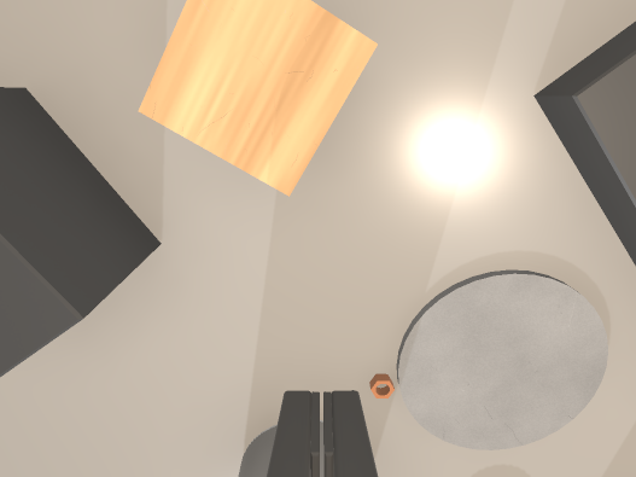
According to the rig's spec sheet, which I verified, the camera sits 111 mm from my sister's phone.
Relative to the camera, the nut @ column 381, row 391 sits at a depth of 191 mm.
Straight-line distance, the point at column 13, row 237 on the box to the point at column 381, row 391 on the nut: 157 mm.
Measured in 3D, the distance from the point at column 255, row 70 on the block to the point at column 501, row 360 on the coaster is 162 mm.
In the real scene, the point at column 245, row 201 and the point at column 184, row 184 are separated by 25 mm, point to point.
